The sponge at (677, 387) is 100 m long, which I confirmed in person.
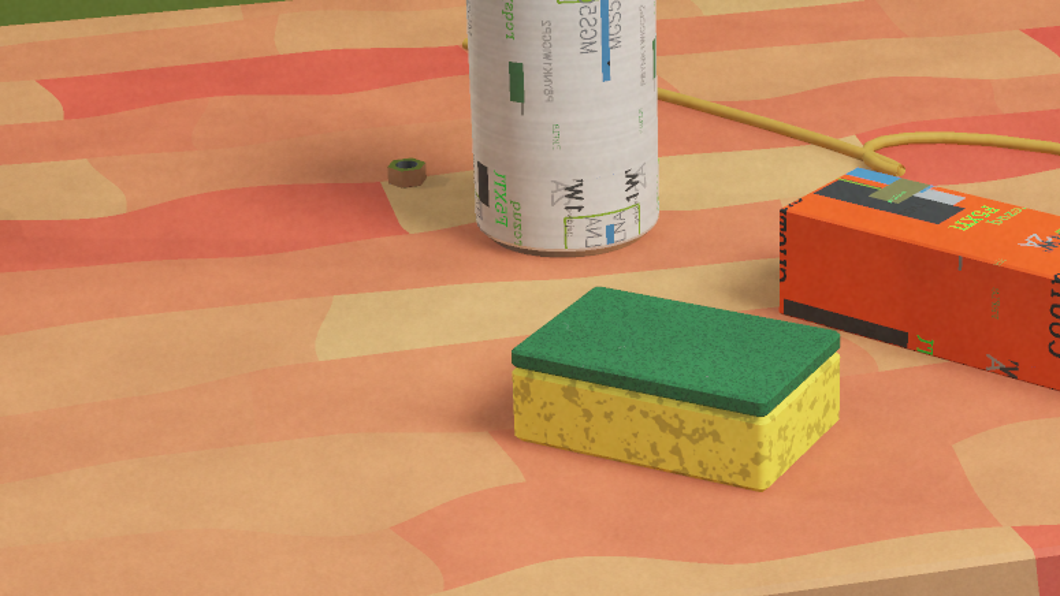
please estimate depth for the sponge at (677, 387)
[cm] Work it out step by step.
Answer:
100 m can't be right, so I'll go by the picture.
Physical span ≈ 10.3 cm
Opposite edges: (512, 357), (838, 419)
Apparent span = √((838 − 512)² + (419 − 357)²) = 332 px
Focal length ≈ 2930 px
Distance from the camera = focal length × physical span / apparent span = 2930 × 10.3 / 332 = 90.9 cm
